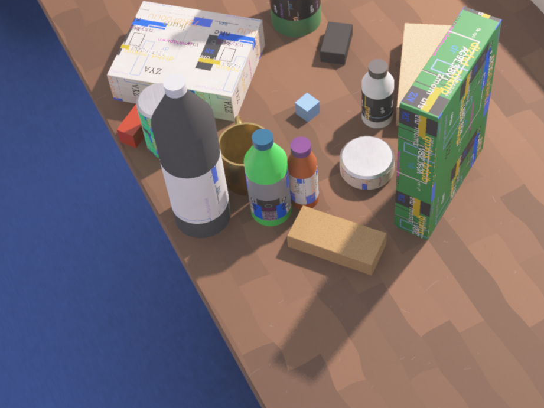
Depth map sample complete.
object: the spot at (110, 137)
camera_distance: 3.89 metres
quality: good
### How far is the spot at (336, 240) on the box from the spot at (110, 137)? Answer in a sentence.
The distance from the spot at (336, 240) on the box to the spot at (110, 137) is 1.97 metres.

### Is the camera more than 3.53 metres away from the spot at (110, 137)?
yes

